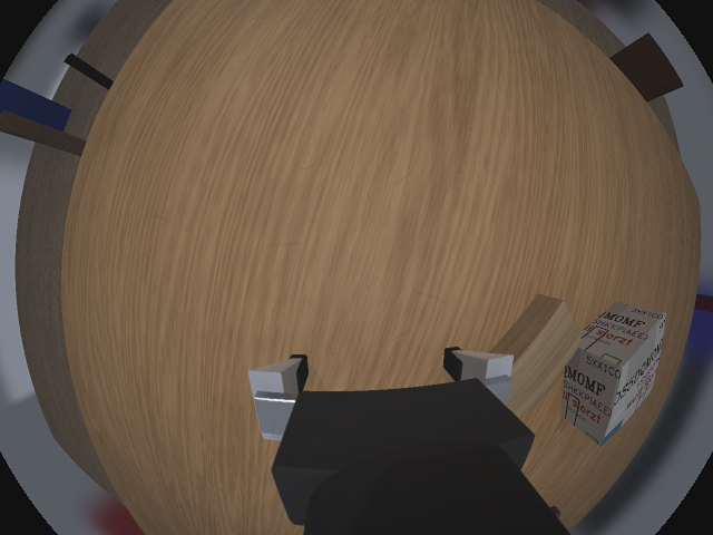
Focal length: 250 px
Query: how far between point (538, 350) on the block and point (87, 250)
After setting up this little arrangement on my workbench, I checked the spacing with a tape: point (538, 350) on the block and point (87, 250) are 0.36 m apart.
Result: 0.36 m
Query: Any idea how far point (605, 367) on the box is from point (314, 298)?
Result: approx. 0.21 m
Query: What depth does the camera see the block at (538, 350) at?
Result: approx. 0.12 m
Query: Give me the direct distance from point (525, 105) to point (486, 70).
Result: approx. 0.04 m
